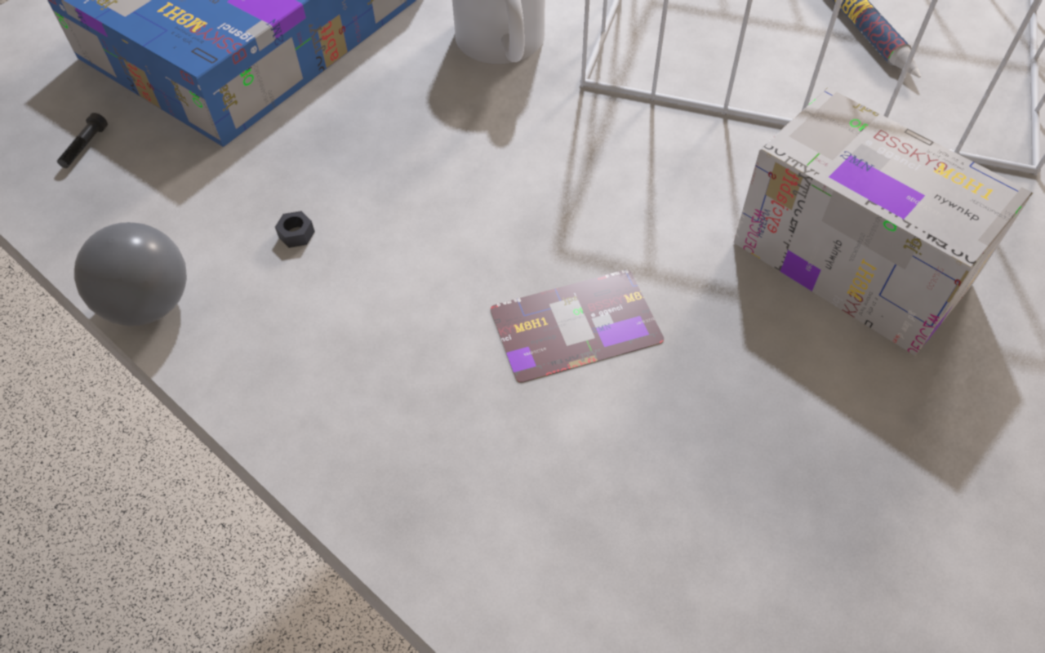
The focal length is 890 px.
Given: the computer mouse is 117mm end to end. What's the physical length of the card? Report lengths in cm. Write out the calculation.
Depth ≈ 49.9 cm
Edges: (502, 345), (646, 304)
Size in pixels = √((646 − 502)² + (345 − 304)²) = 150 px
Actual size = depth × size in pixels / focal length = 49.9 × 150 / 890 = 8.4 cm
